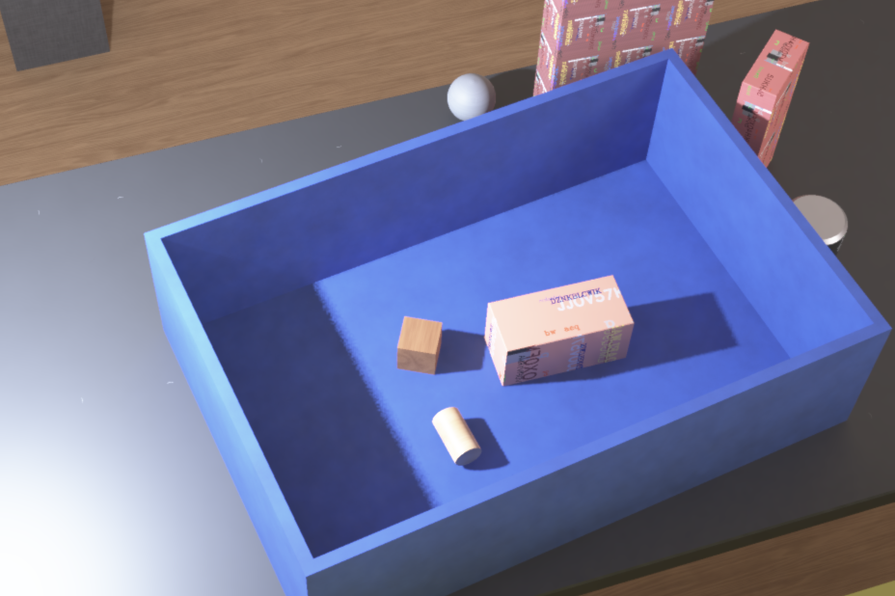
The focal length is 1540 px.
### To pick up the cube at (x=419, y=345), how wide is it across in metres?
0.04

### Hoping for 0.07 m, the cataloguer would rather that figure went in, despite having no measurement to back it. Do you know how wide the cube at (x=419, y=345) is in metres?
0.04

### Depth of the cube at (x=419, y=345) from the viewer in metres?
1.58

